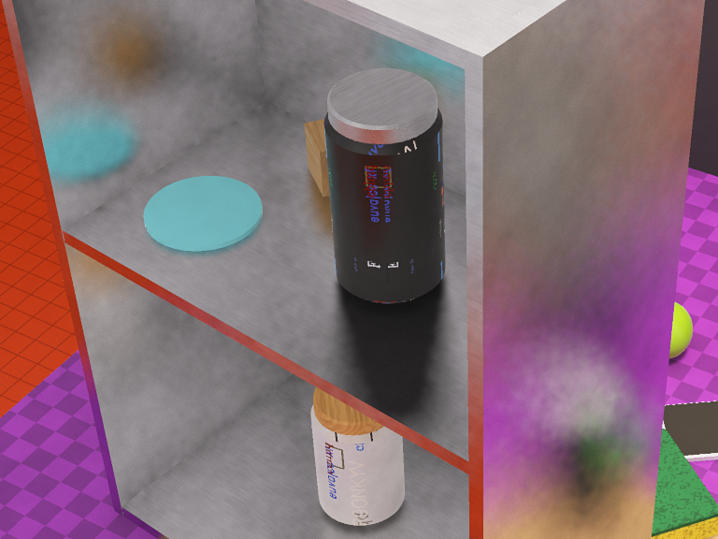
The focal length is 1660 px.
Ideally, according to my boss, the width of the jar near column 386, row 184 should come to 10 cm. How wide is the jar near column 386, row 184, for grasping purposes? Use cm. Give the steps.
Depth ≈ 114.3 cm
Edge pixels: (329, 187), (443, 184)
Size in the image = √((443 − 329)² + (187 − 184)²) = 114 px
Physical size = depth × size in the image / focal length = 114.3 × 114 / 1660 = 7.8 cm
